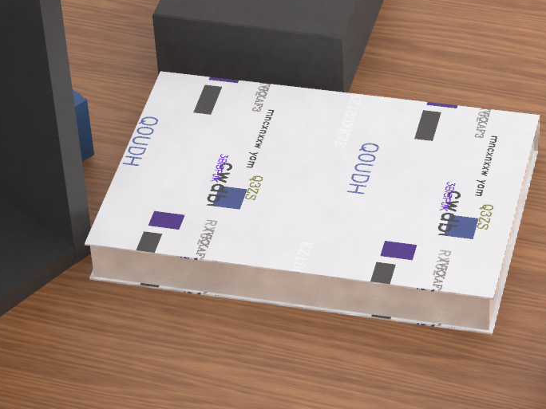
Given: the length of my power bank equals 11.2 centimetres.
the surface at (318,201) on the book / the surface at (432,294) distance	8.1 centimetres.
